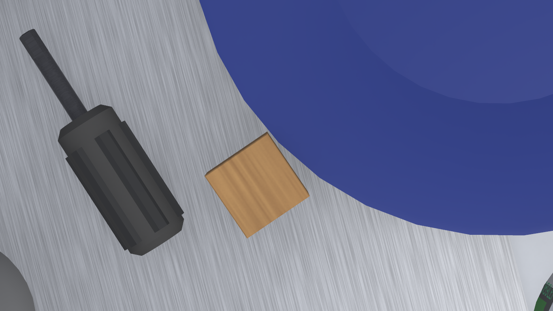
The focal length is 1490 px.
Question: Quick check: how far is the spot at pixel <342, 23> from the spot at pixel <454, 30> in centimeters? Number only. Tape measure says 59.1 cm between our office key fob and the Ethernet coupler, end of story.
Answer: 4.3

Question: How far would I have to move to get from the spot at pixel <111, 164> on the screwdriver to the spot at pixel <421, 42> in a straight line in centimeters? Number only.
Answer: 12.7

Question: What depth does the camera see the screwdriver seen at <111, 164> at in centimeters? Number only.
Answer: 55.2

